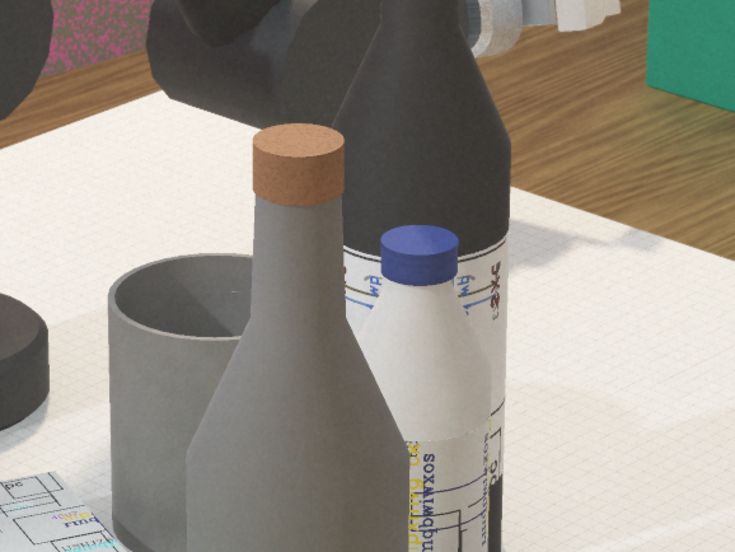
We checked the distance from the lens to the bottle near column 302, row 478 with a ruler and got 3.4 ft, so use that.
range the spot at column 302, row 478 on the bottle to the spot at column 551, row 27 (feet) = 9.7
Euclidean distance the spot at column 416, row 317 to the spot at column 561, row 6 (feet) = 1.3
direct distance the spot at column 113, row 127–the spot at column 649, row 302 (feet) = 1
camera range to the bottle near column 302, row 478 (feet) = 3.4
